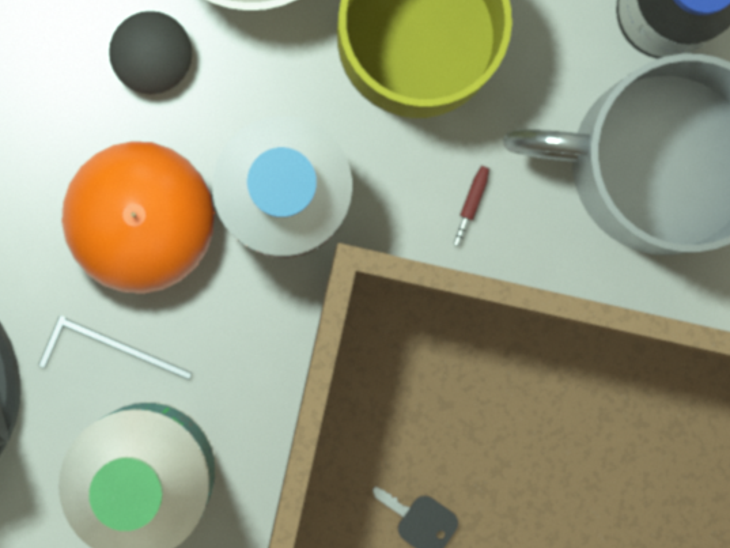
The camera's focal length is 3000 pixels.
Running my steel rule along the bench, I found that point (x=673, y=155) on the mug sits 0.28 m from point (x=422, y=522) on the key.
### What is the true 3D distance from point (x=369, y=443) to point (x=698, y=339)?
0.25 m

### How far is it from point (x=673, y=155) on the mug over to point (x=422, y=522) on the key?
0.28 m

